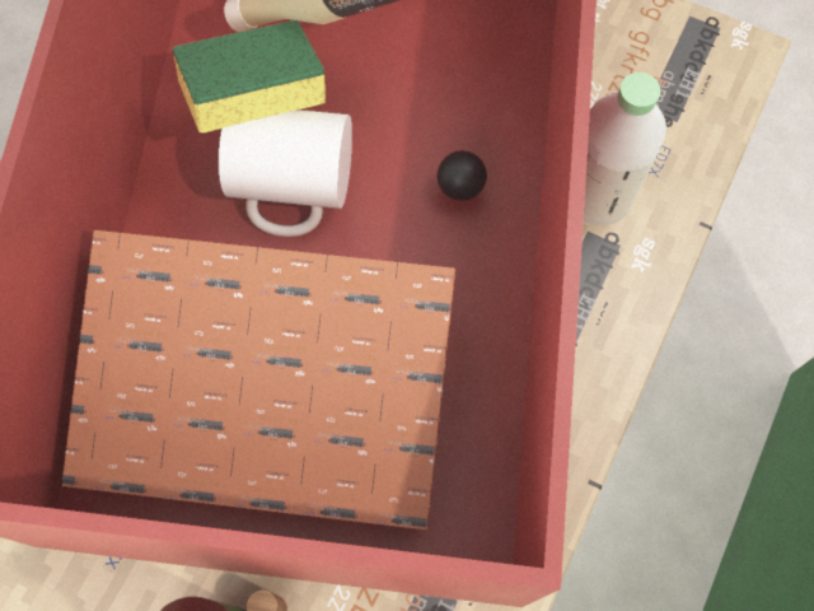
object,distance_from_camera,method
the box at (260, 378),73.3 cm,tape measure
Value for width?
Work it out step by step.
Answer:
Depth = 73.3 cm (given)
Endpoints: (244, 507), (274, 250)
Size in pixels = sqrt((274 - 244)^2 + (507 - 250)^2) = 259 px
Focal length ≈ 950 px
True size = depth * size in pixels / focal length = 73.3 * 259 / 950 = 20.0 cm
